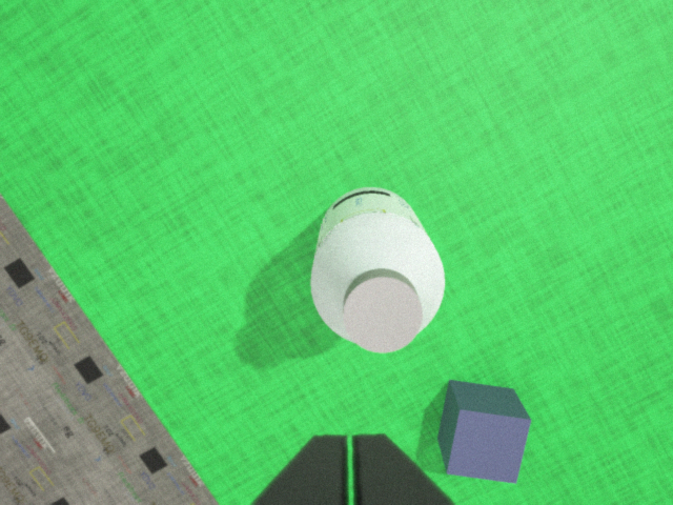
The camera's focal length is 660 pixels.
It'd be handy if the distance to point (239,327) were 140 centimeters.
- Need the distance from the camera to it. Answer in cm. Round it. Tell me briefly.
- 40 centimeters, roughly.
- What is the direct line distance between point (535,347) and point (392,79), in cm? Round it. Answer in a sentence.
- It comes to 18 centimeters.
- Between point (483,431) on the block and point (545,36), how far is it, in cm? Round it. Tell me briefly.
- Estimated: 22 centimeters.
